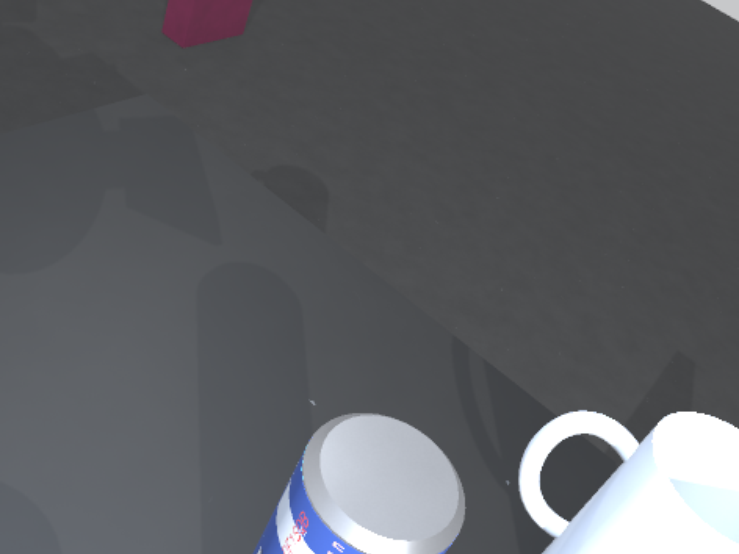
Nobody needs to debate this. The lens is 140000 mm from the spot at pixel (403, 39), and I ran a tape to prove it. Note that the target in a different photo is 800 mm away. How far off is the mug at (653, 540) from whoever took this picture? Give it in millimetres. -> 344 mm
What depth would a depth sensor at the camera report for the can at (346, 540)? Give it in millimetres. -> 244 mm
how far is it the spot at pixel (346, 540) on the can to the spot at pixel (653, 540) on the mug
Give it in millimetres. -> 158 mm
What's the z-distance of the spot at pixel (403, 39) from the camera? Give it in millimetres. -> I think there's been a mix-up: it looks like 2727 mm, not 140000 mm.
